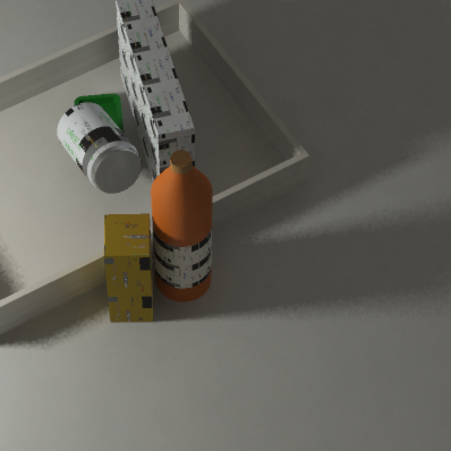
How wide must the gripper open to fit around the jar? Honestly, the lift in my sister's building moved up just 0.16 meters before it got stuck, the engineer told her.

0.09 meters

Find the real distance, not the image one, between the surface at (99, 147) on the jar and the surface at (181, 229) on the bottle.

0.24 meters

